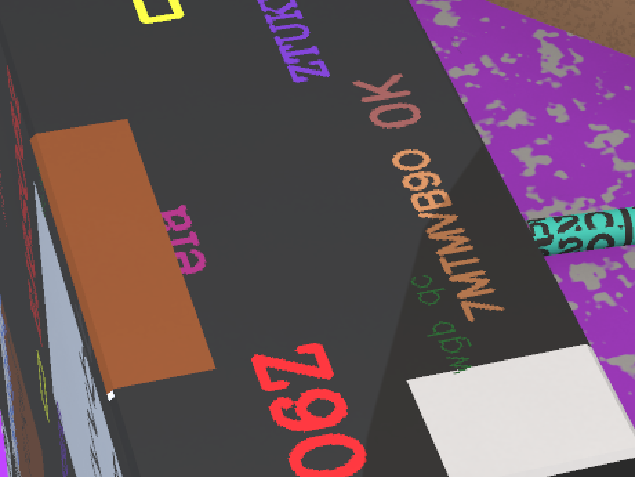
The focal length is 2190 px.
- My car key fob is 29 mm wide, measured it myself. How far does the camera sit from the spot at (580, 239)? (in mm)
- 564 mm
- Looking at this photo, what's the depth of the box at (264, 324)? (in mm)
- 258 mm
